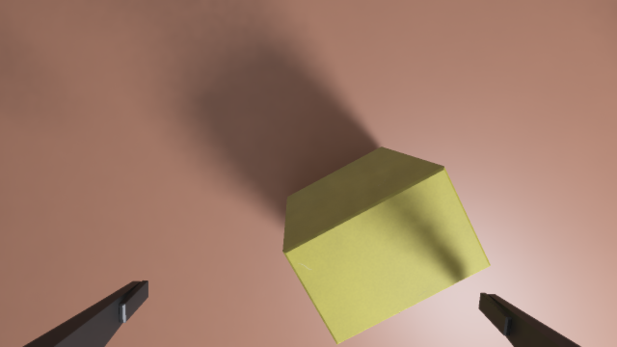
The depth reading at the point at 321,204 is 14 centimetres.
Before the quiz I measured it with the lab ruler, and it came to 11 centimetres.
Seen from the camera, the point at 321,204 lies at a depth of 11 centimetres.
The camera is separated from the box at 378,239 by 9 centimetres.
